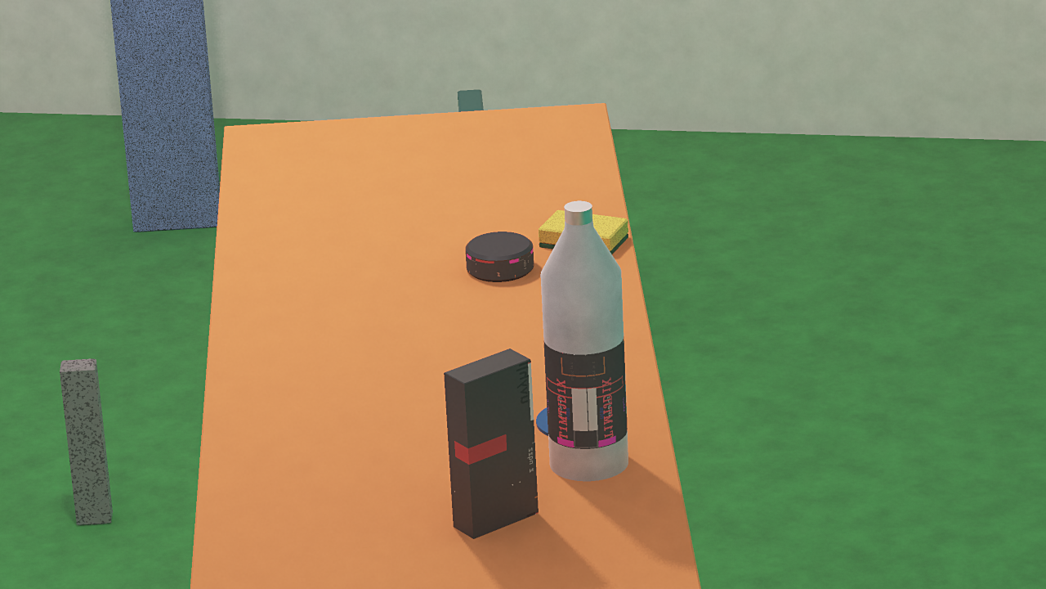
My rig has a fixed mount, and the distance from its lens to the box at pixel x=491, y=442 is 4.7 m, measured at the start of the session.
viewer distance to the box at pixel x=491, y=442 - 4.7 m
